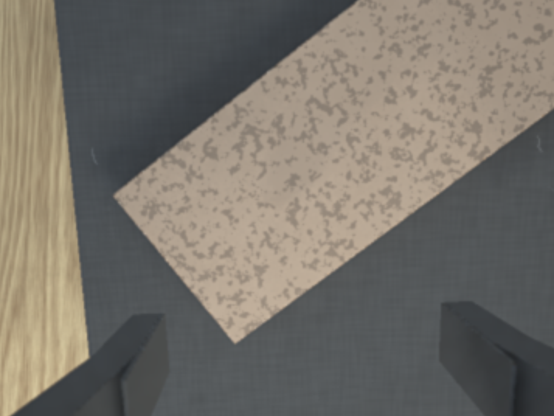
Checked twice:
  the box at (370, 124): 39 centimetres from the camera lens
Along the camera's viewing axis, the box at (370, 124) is 39 centimetres out.
